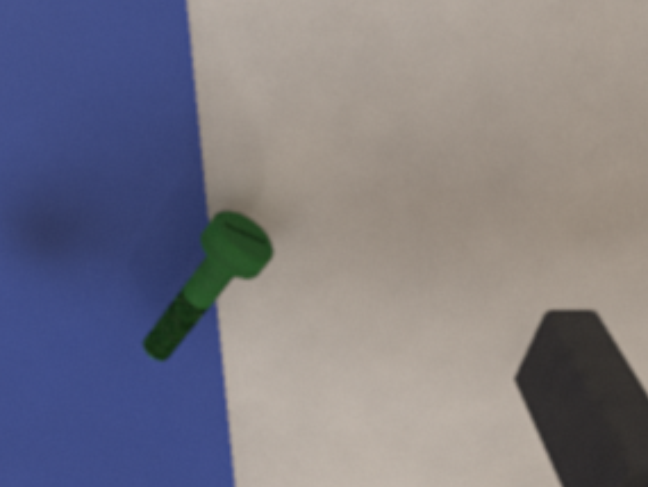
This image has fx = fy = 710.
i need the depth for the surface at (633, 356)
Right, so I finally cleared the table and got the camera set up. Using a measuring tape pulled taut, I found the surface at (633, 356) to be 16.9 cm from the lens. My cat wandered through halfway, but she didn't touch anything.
16.9 cm
